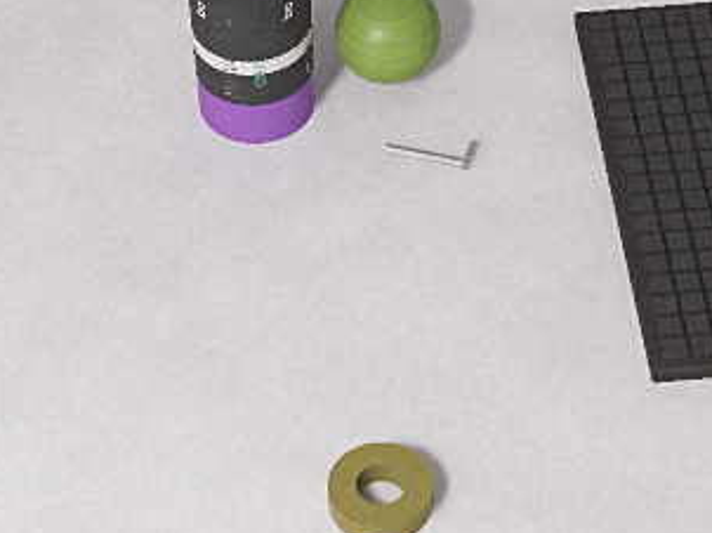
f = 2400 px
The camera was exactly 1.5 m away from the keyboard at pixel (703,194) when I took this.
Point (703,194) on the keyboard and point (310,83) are 0.3 m apart.
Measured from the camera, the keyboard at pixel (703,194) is 1.5 m away.
